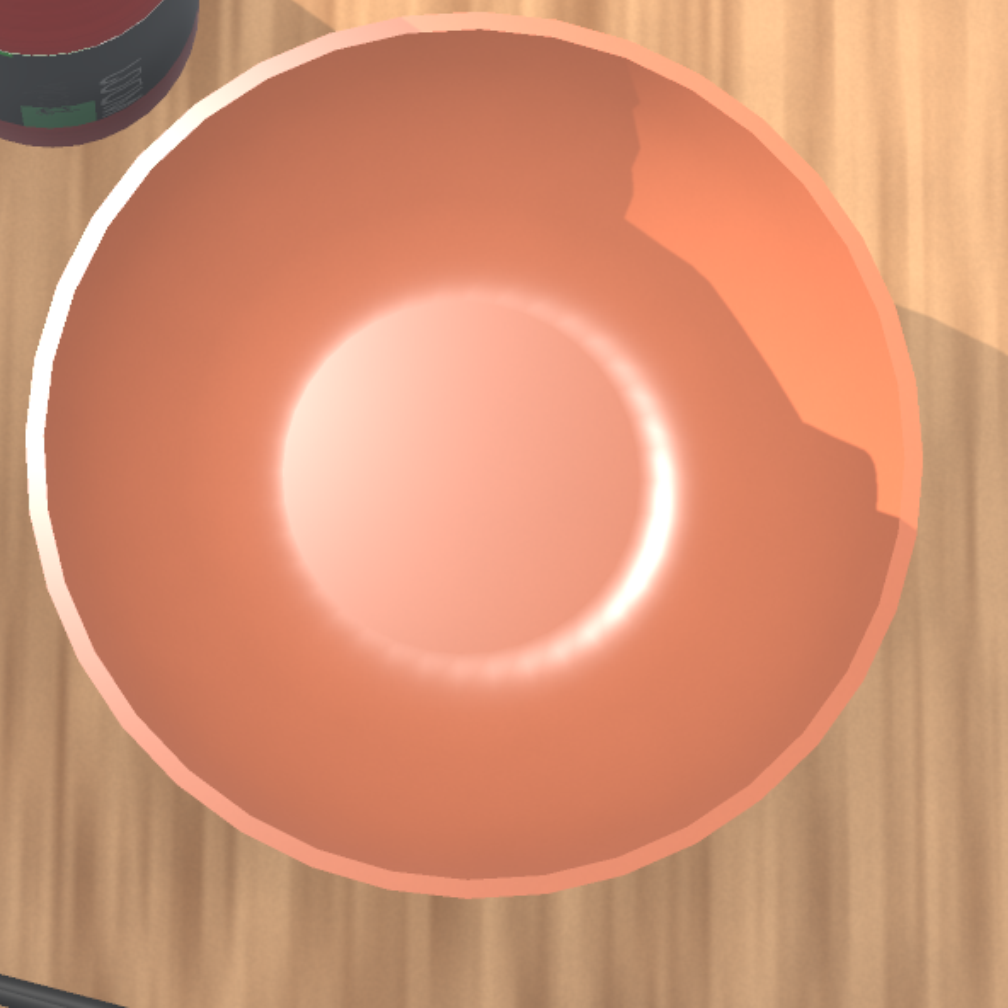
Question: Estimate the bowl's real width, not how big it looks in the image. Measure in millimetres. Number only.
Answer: 145

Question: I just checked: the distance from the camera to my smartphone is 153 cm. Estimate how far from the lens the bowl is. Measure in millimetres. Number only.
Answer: 702

